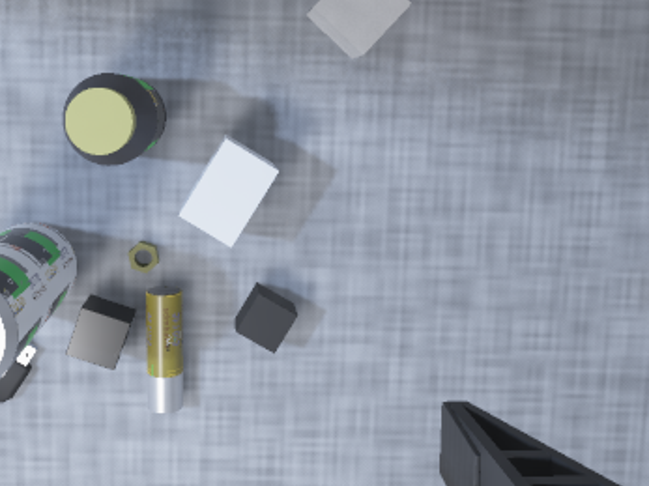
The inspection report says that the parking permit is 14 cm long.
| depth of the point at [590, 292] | 47.2 cm |
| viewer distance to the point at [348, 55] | 42.2 cm |
